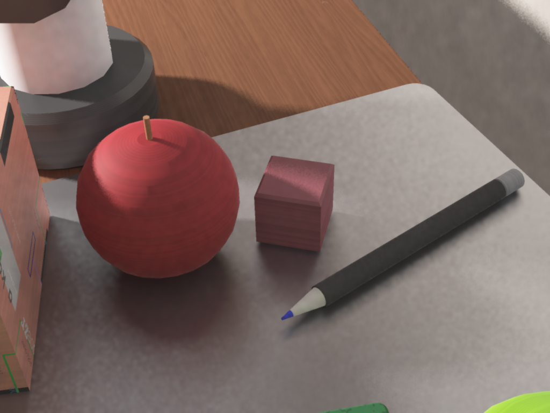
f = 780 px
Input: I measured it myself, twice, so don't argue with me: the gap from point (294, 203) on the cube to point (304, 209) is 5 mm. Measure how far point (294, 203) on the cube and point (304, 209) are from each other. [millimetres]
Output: 5
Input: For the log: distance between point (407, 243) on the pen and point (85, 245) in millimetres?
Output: 143
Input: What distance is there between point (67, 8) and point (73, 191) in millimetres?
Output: 86
